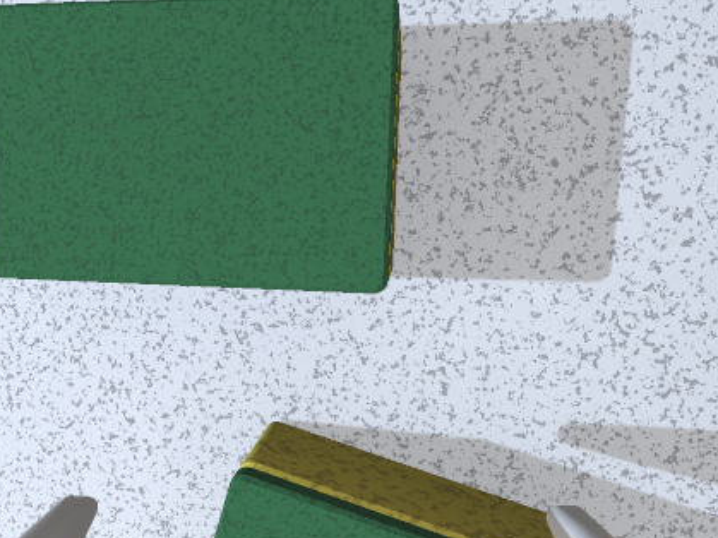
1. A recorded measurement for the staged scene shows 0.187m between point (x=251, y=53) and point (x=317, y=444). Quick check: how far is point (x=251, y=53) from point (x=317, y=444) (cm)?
18.7 cm.
